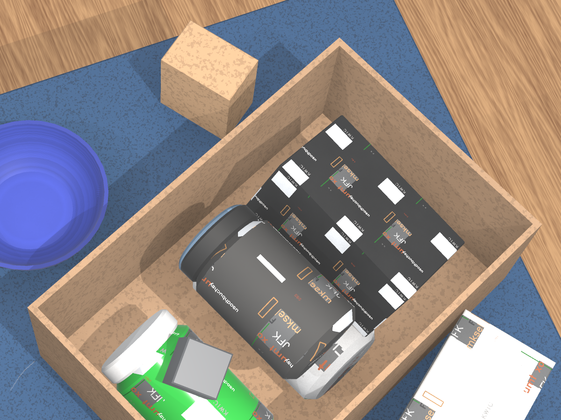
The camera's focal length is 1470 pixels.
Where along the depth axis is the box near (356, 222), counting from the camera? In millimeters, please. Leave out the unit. 1006
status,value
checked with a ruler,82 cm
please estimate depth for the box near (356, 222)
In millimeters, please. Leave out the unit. 820
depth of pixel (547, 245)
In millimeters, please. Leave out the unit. 1660
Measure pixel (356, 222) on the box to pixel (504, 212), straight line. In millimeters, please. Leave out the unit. 96
